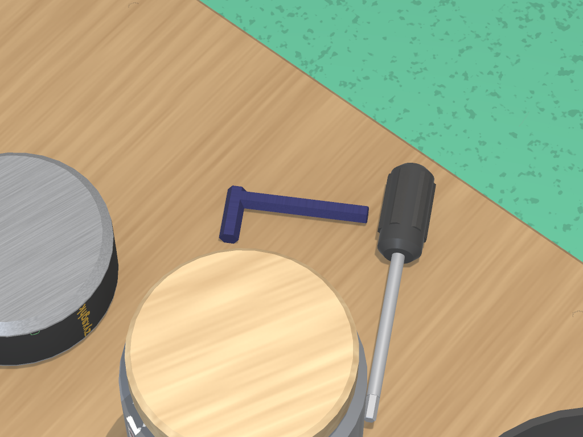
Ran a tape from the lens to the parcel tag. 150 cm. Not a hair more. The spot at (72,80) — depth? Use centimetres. 84 cm
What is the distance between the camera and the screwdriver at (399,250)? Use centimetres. 78 cm
